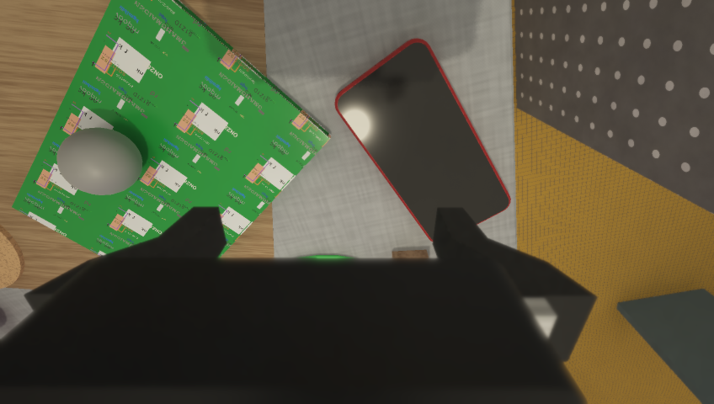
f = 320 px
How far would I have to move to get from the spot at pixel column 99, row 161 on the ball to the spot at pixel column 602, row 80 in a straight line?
63.9 centimeters
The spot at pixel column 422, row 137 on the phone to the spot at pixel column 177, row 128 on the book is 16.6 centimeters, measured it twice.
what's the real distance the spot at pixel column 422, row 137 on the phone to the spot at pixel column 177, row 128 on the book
16.6 centimeters
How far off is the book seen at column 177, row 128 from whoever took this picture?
21.7 centimeters
